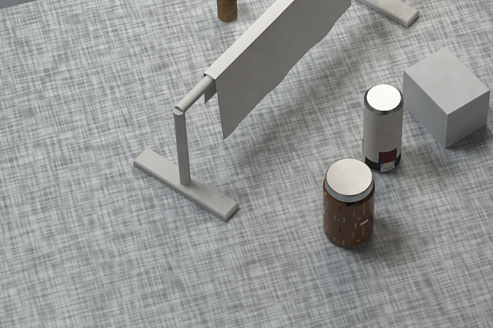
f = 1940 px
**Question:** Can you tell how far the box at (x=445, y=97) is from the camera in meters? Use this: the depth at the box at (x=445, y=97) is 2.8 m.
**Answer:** 2.8 meters

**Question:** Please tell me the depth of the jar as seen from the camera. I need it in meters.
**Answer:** 2.65 meters

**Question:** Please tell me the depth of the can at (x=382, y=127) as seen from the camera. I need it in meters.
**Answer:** 2.73 meters

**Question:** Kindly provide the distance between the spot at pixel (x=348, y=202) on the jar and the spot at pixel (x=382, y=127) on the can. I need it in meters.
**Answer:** 0.14 meters

